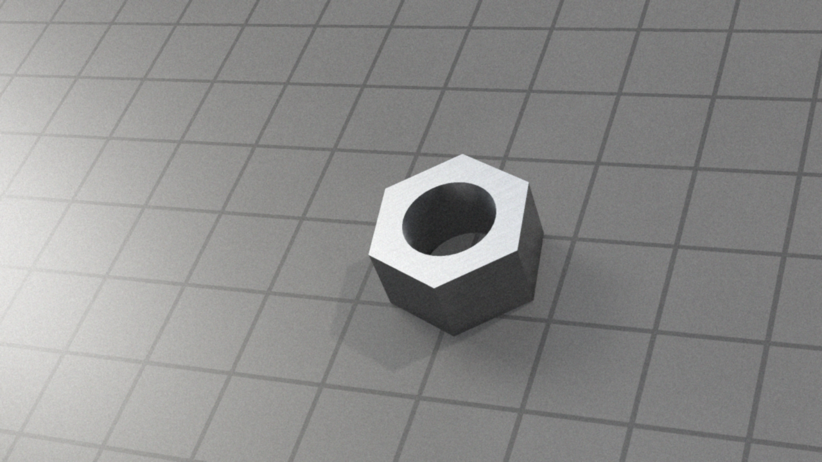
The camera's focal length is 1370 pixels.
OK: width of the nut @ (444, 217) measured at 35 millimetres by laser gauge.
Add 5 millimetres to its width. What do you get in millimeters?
40 millimetres

